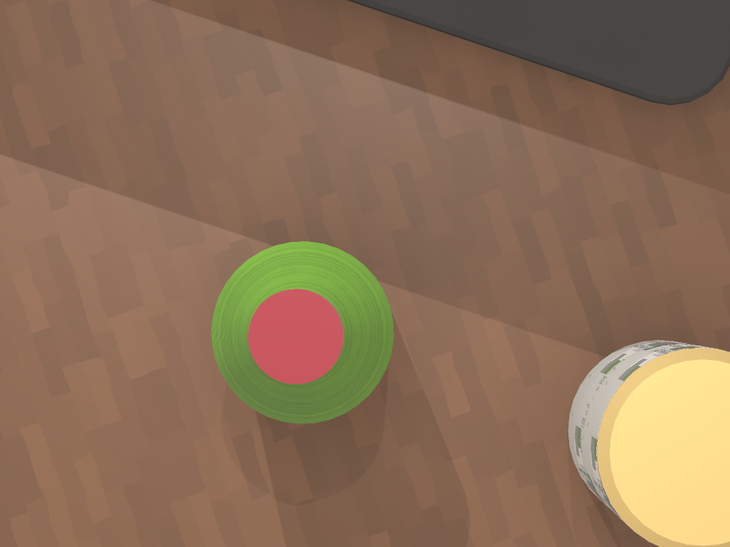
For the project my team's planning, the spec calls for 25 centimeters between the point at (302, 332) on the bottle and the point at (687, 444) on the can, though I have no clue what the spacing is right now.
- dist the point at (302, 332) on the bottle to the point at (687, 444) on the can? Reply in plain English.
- Around 15.9 centimeters, point to point.
